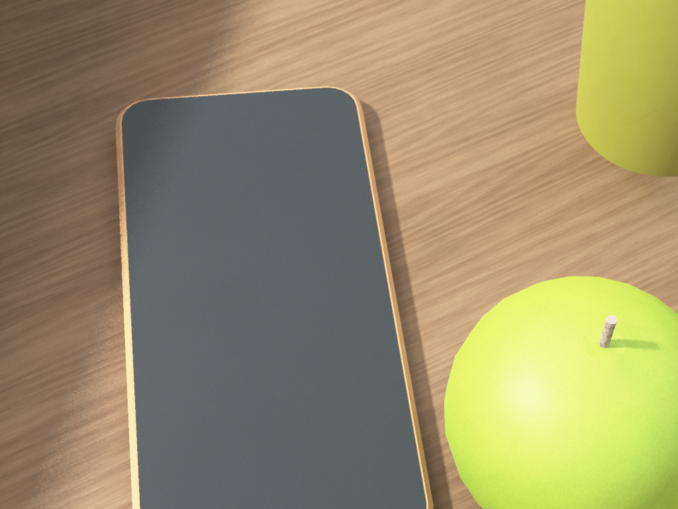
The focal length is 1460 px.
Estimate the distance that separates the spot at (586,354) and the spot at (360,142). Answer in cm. About 13.5 cm.
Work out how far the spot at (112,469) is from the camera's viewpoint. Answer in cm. About 39.3 cm.
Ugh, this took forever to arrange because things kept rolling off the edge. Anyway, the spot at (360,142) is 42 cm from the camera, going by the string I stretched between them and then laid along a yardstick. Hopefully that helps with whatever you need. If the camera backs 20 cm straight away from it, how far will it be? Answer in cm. 62 cm.
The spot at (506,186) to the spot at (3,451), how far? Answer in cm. About 15.9 cm.
